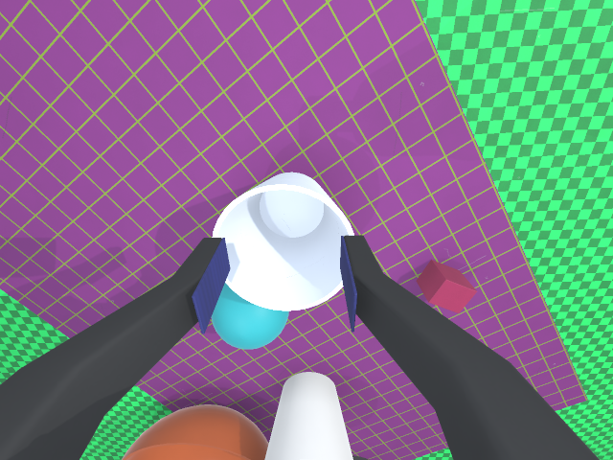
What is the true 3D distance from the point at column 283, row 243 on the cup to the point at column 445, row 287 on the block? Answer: I get 140 mm.
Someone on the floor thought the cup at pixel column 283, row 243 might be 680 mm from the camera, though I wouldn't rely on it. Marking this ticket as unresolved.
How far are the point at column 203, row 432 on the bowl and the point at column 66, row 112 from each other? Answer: About 311 mm, straight-line.
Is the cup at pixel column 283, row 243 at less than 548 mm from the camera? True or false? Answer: True
